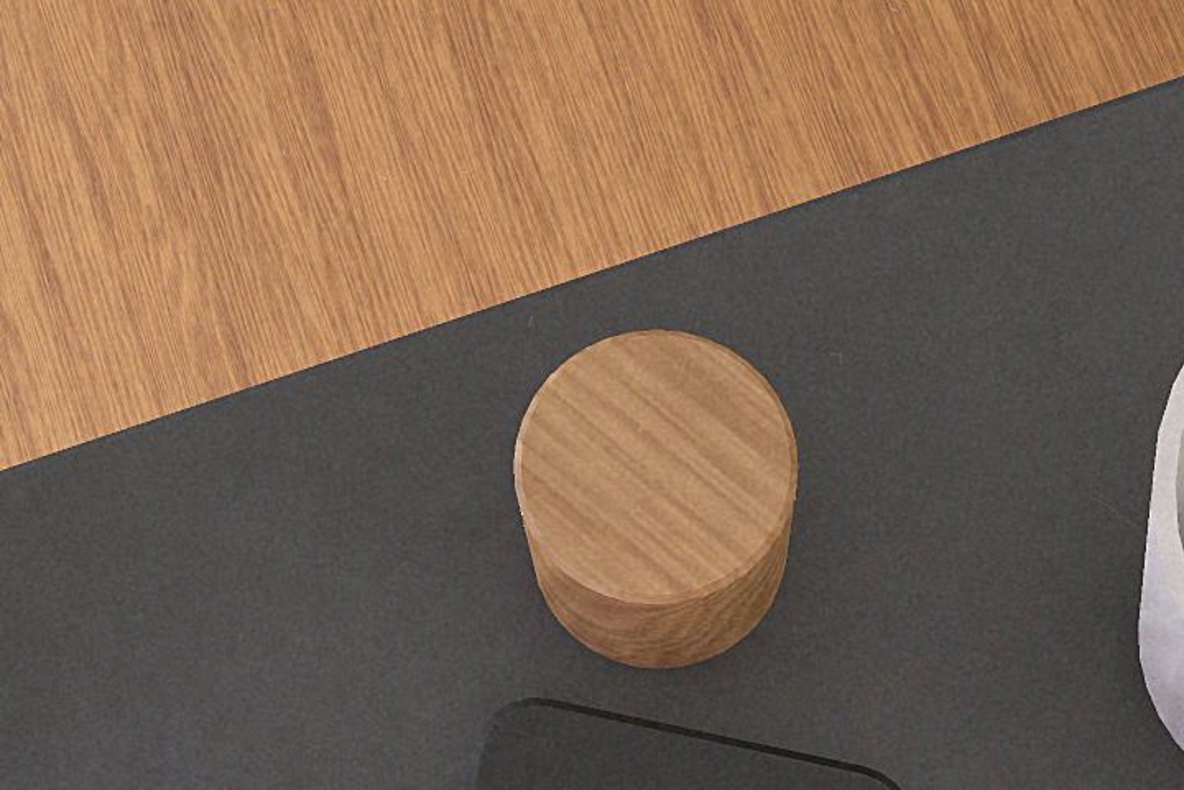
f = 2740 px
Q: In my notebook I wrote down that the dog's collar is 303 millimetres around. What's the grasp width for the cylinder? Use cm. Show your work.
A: Distance from the camera ≈ 40.3 cm
Endpoints: (527, 530), (797, 465)
Size in the image = √((797 − 527)² + (530 − 465)²) = 278 px
Physical size = distance from the camera × size in the image / focal length = 40.3 × 278 / 2740 = 4.1 cm
